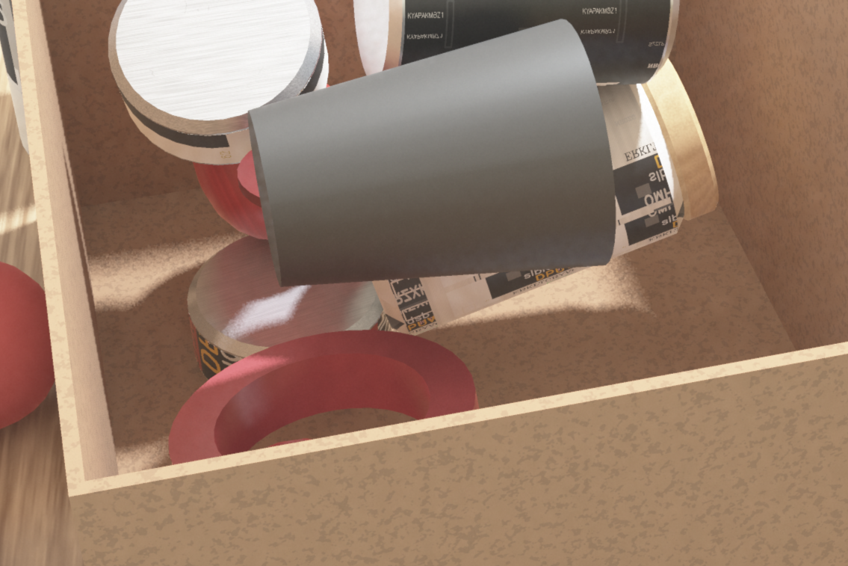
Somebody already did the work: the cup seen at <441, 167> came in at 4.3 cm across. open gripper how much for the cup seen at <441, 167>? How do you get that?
Physical size = 4.3 cm (given)
So the width is 4.3 cm.
